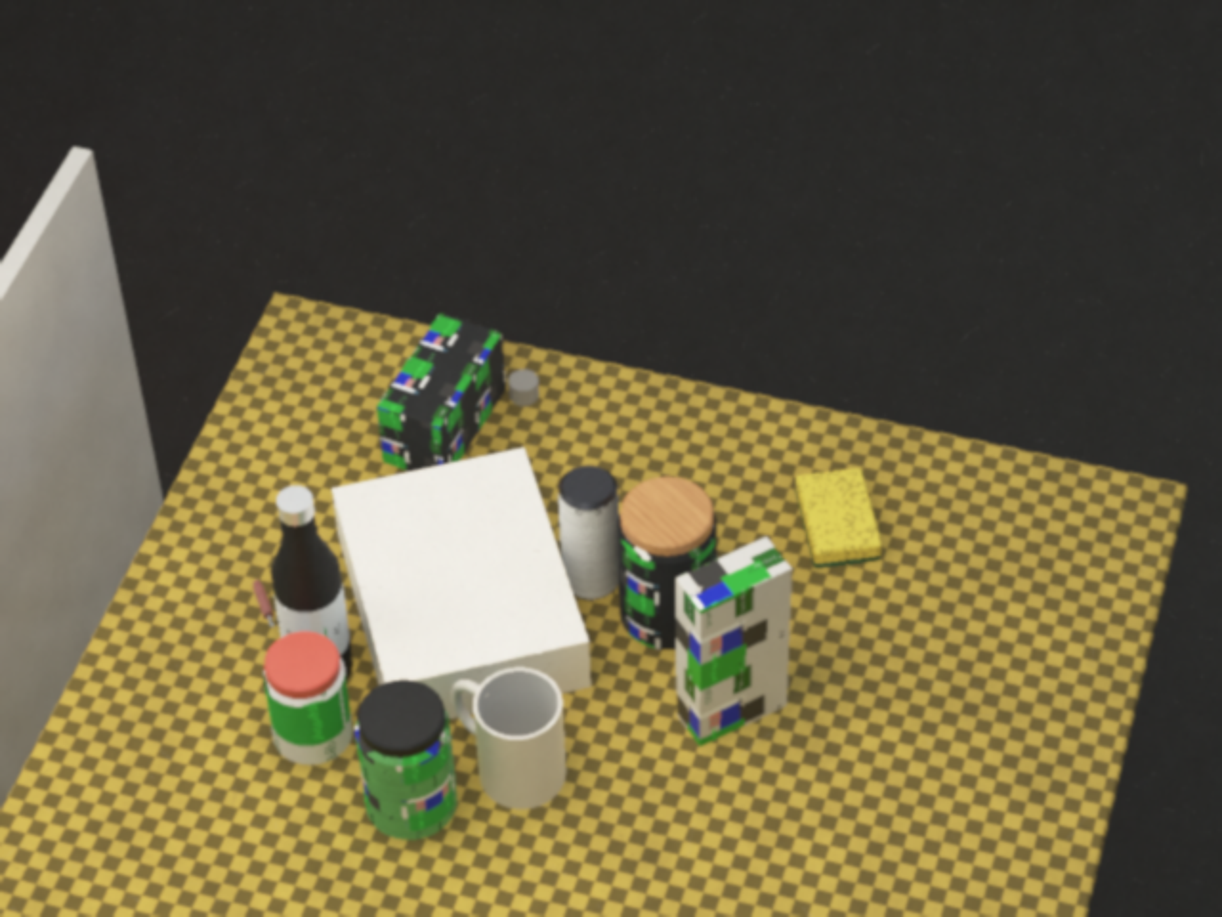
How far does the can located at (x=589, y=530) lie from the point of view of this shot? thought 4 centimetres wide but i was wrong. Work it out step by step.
True size ≈ 4.8 cm
Opposite edges: (562, 532), (615, 532)
Size in the image = 615 - 562 = 53 px
Focal length ≈ 2980 px
Distance from the camera = focal length * true size / size in the image = 2980 * 4.8 / 53 = 269.9 cm
